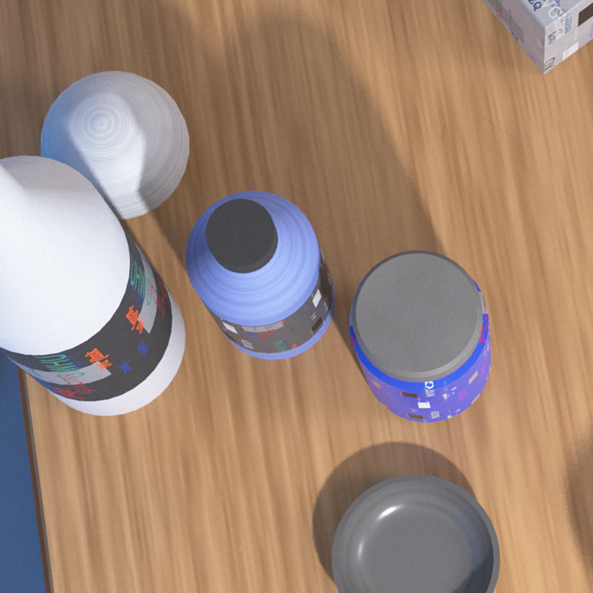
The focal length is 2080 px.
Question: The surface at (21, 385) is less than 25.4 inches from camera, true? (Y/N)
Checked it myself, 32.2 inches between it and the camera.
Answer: N.

